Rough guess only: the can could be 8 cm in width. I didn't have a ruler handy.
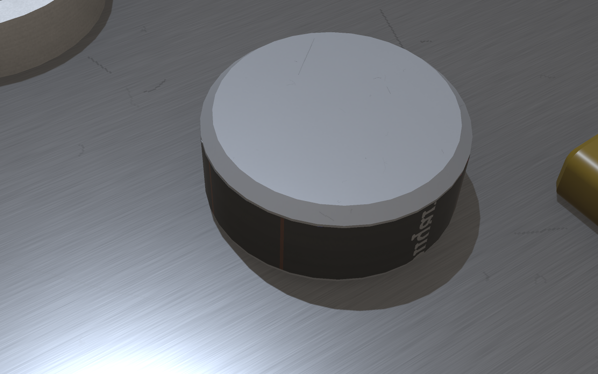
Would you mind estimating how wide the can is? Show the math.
Distance ≈ 23.9 cm
Edges: (202, 156), (469, 156)
Size in pixels = 469 − 202 = 267 px
Focal length ≈ 800 px
Real size = distance × size in pixels ÷ focal length = 23.9 × 267 ÷ 800 = 8.0 cm
